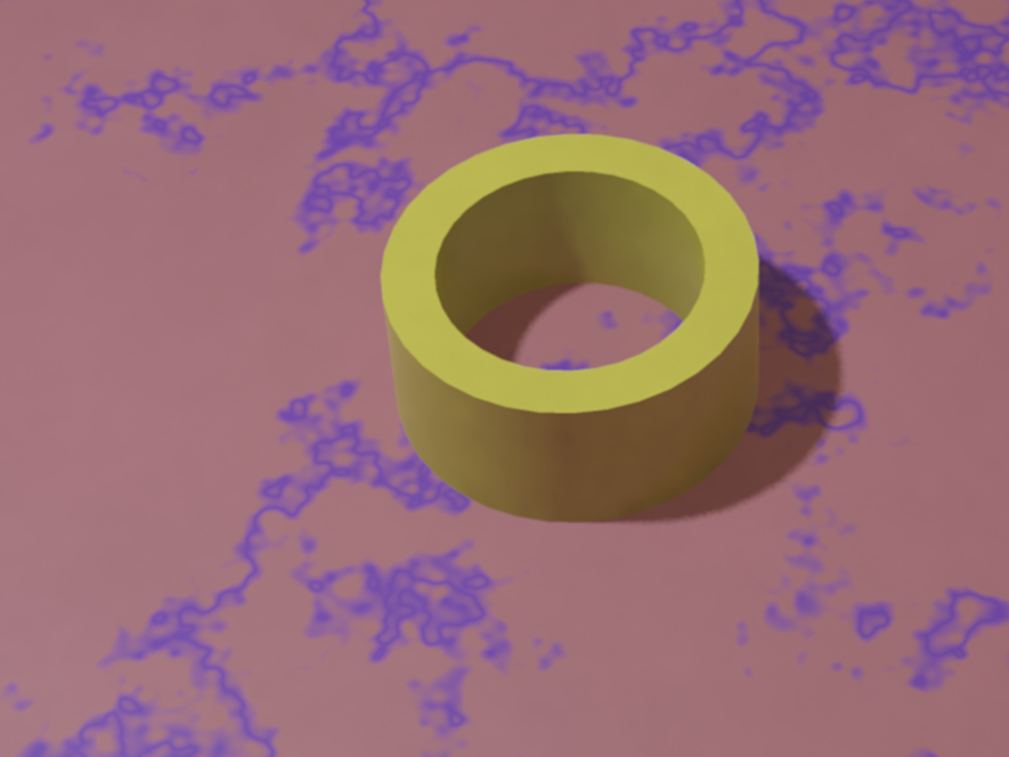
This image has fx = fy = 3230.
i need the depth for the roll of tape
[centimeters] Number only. 95
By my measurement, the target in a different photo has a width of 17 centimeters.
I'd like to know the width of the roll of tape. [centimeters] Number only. 10.2
